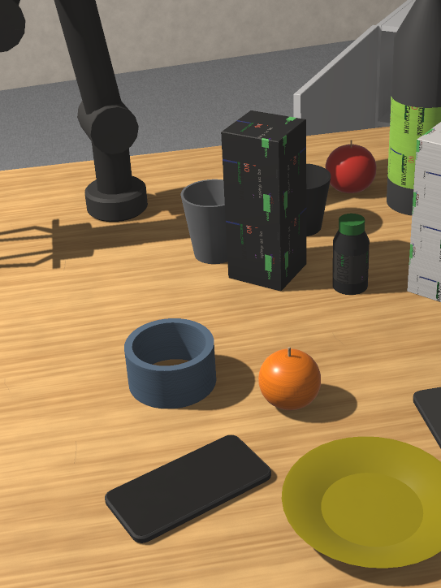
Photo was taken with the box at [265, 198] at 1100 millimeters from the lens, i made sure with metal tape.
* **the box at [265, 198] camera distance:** 1100 millimeters.
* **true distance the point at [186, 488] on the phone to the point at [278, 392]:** 137 millimeters.
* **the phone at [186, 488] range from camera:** 870 millimeters.
